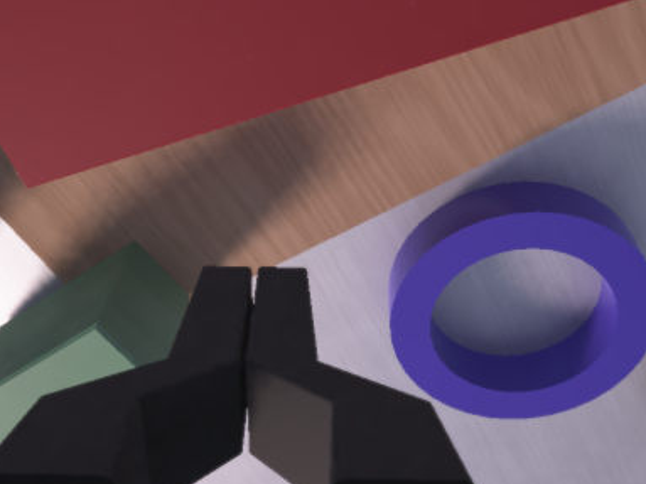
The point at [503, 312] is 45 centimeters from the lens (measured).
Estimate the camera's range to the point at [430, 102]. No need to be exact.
38 centimeters.
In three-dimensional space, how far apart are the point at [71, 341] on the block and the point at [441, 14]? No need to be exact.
23 centimeters.
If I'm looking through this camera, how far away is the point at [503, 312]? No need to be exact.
45 centimeters.
